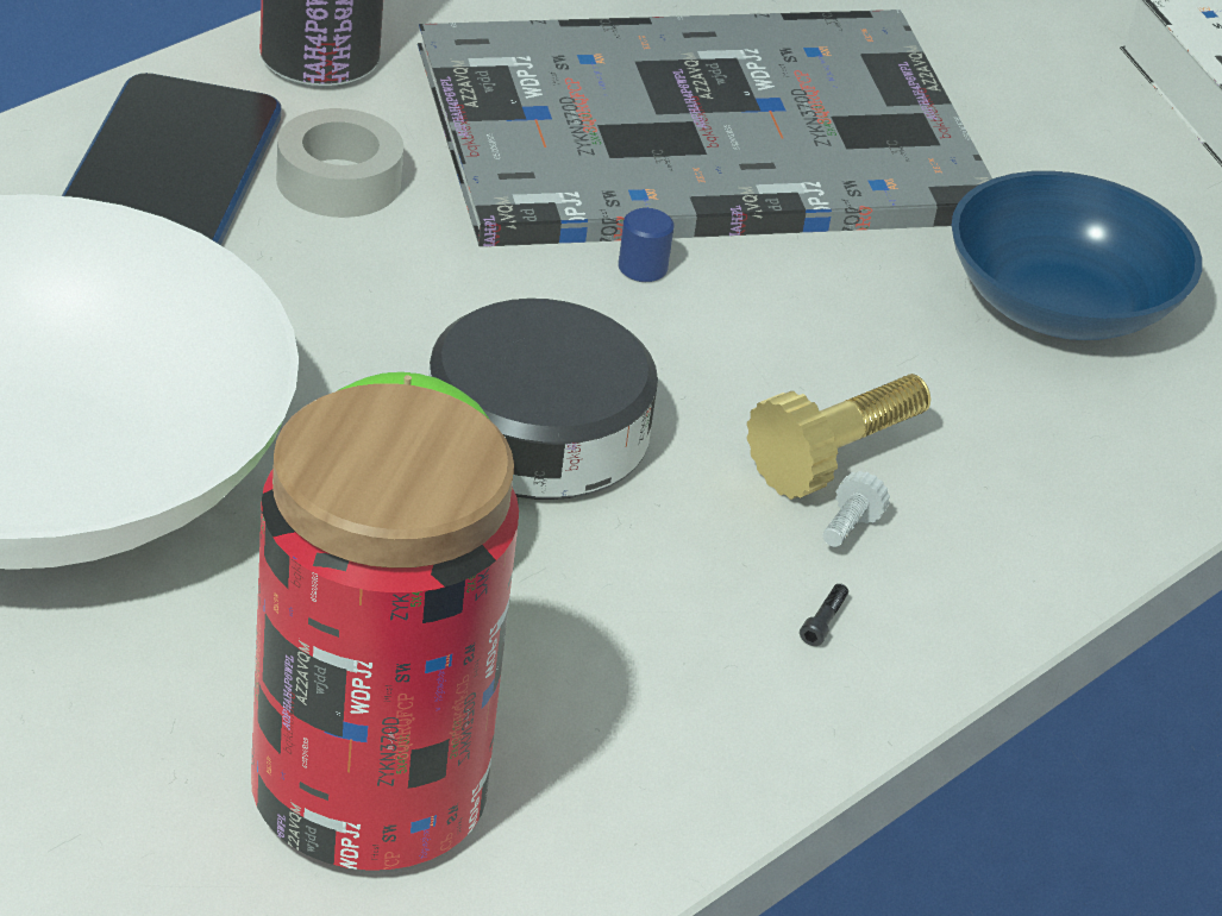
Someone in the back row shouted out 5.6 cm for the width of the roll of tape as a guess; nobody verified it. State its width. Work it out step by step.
Depth ≈ 119.8 cm
Endpoints: (277, 162), (401, 162)
Span in pixels = 401 − 277 = 124 px
Focal length ≈ 2920 px
Actual span = depth × span in pixels ÷ focal length = 119.8 × 124 ÷ 2920 = 5.1 cm
